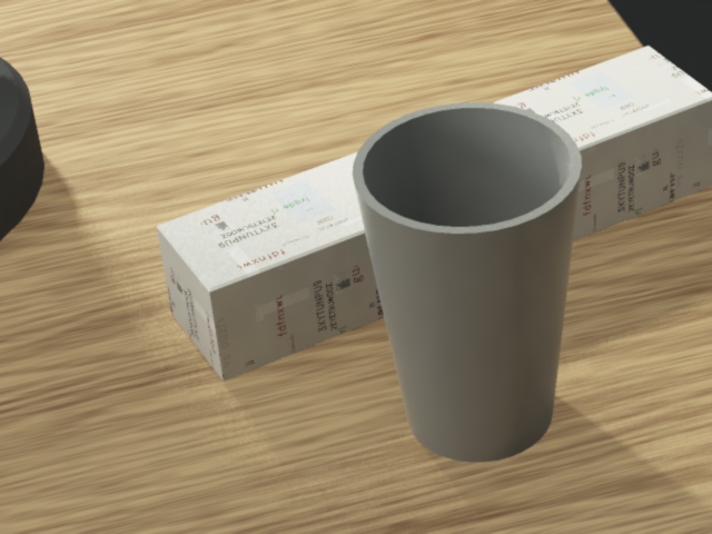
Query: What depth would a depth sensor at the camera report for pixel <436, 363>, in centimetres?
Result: 57.4
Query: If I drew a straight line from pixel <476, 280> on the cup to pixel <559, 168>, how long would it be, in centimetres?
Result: 4.9
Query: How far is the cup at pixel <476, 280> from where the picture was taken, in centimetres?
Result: 54.7
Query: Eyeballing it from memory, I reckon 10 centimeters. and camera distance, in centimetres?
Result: 54.7
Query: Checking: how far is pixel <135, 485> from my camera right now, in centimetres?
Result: 60.4
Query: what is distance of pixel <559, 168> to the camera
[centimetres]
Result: 57.3
